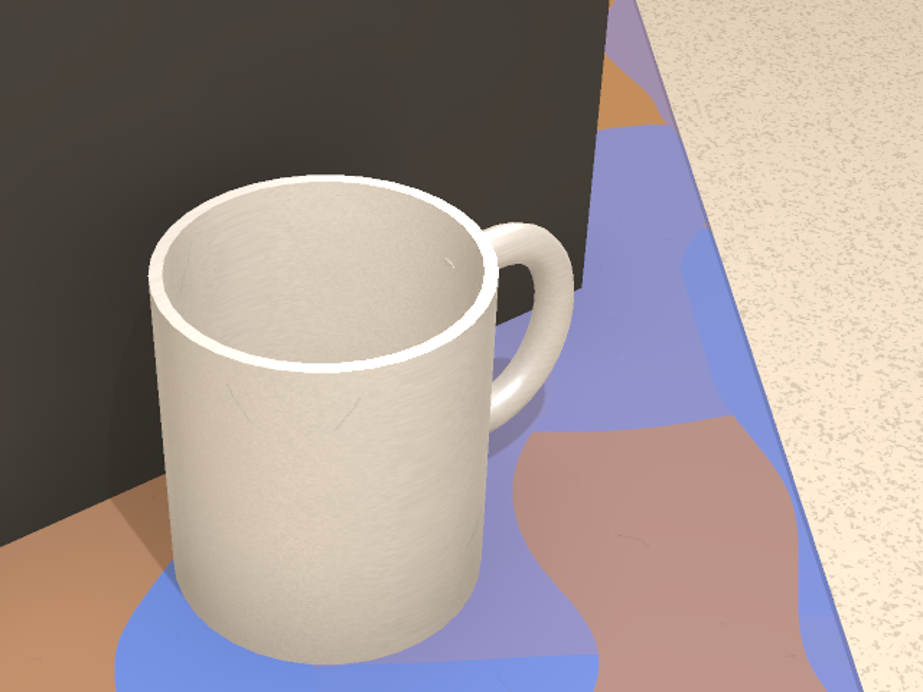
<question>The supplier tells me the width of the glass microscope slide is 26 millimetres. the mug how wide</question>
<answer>79 millimetres.</answer>
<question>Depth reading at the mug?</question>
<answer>355 millimetres.</answer>
